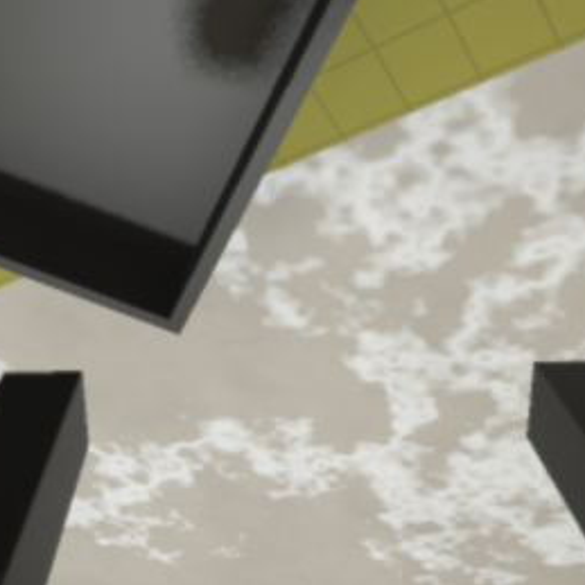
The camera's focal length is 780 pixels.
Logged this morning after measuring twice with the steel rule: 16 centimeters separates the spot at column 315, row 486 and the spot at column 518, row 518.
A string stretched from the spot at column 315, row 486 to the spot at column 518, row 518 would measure 16 centimeters.
